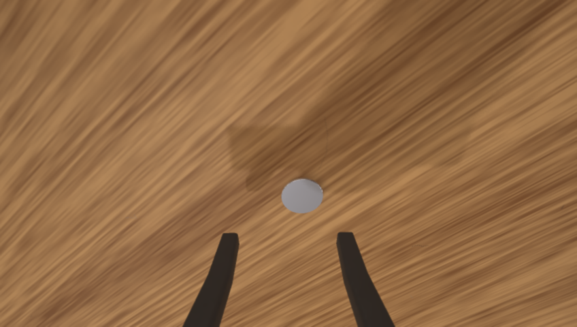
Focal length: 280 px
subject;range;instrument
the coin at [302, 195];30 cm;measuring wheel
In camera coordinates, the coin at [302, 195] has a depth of 30 cm.
